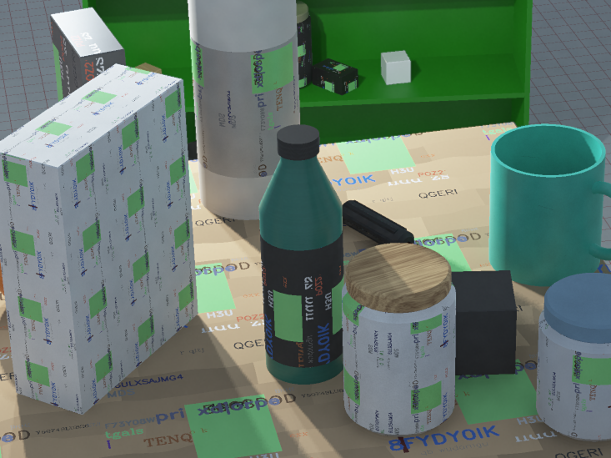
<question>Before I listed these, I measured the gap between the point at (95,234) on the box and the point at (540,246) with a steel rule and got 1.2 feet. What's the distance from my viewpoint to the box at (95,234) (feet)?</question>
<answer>Around 4.7 feet</answer>
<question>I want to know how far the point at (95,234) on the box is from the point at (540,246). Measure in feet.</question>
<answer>1.2 feet</answer>
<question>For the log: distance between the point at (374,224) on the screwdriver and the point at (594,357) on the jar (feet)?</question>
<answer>Around 1.1 feet</answer>
